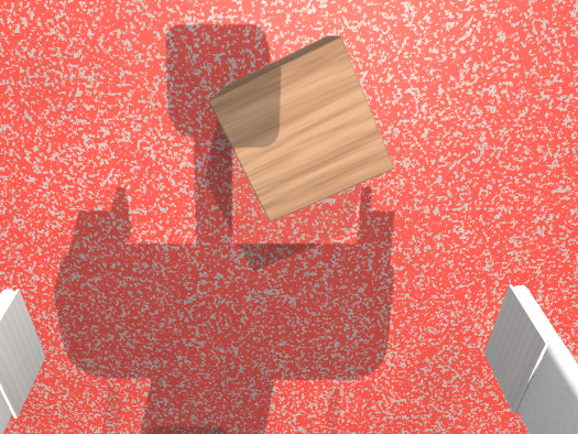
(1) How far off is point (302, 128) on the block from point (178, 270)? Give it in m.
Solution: About 0.116 m.
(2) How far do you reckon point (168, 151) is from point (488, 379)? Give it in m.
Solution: About 0.213 m.
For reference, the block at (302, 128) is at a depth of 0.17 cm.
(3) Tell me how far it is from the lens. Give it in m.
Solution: 0.17 cm can't be right. It looks like about 0.17 m.
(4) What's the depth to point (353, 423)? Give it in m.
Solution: About 0.285 m.
